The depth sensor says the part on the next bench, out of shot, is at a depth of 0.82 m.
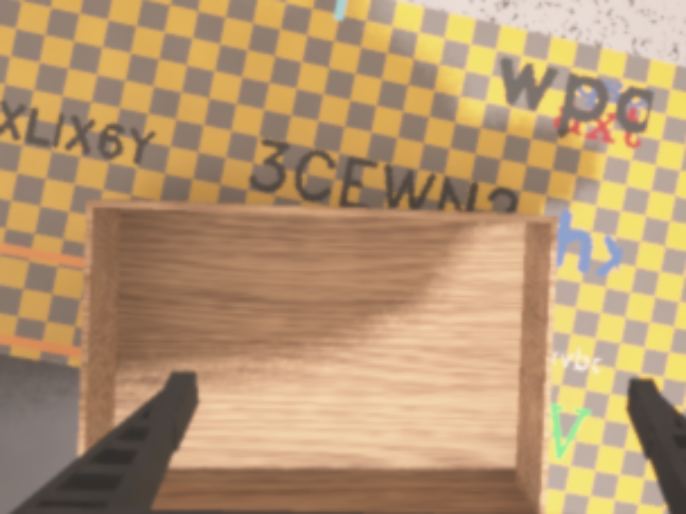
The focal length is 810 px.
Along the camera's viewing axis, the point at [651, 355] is 0.34 m out.
